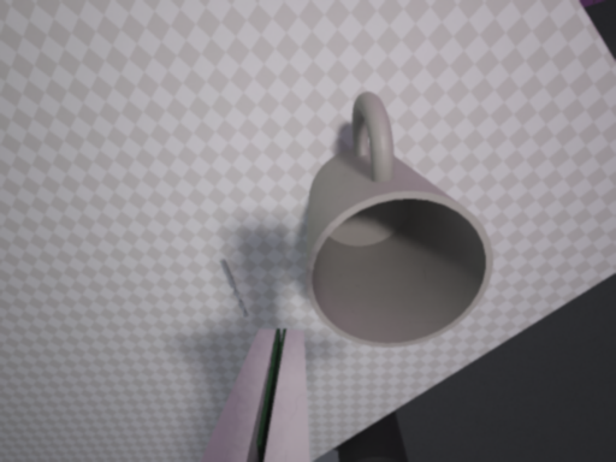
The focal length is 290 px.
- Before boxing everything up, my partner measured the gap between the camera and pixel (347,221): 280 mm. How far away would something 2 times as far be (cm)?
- 56 cm.
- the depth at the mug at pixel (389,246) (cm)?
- 27.3 cm.
